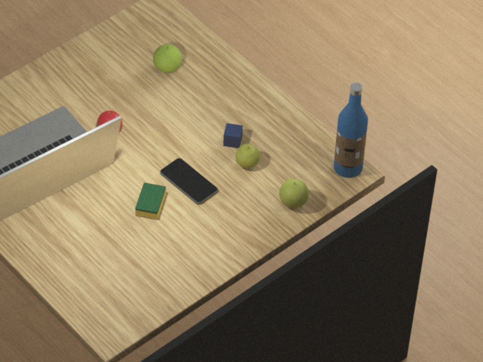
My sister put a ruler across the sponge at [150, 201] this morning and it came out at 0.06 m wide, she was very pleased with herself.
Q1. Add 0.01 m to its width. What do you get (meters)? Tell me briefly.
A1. Going by the figure you gave, it's 0.07 m.

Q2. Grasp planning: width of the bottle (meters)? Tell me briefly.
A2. 0.07 m

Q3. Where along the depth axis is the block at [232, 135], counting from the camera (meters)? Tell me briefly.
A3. The camera is 4.33 m from the block at [232, 135].

